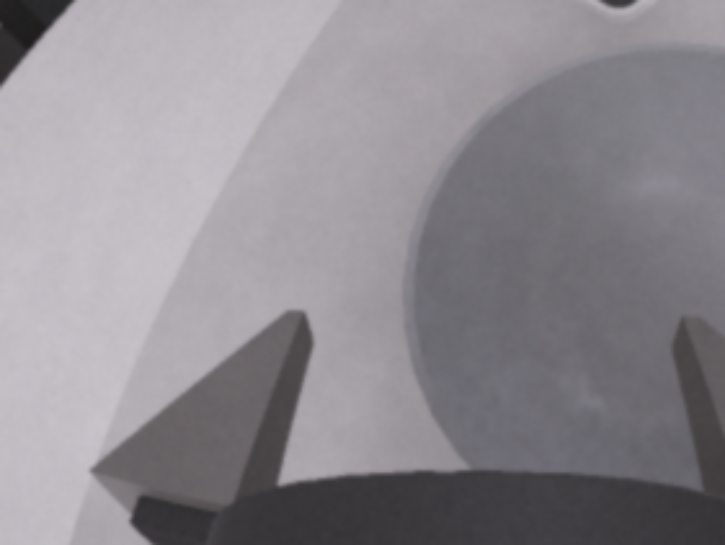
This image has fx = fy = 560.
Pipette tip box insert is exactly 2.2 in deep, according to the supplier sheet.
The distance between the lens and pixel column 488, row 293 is 6.5 in.
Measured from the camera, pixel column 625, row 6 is 7.6 in away.
